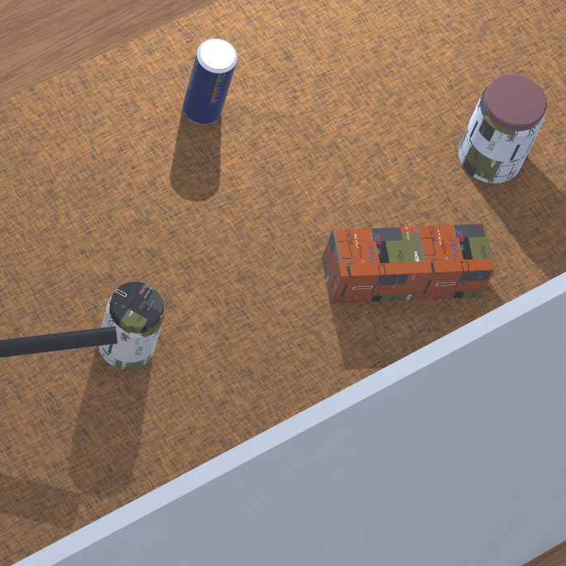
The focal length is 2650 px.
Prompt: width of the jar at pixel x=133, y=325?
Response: 0.07 m.

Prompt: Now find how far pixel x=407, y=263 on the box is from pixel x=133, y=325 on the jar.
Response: 0.38 m.

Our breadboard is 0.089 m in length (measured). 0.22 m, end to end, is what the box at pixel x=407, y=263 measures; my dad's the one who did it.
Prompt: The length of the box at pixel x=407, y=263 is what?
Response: 0.22 m.

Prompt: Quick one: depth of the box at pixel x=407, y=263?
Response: 3.47 m.

